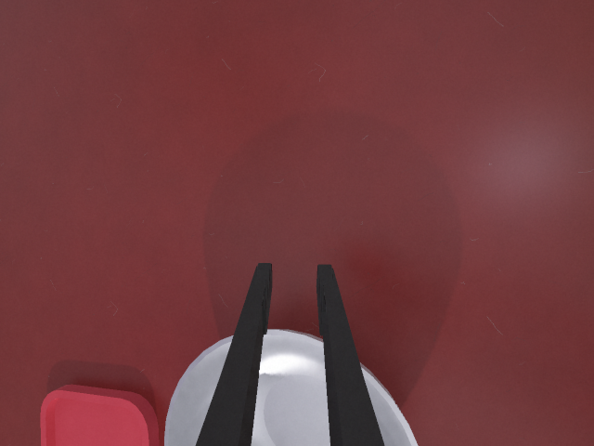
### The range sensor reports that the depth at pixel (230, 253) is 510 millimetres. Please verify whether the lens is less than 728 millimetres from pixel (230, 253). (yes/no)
yes

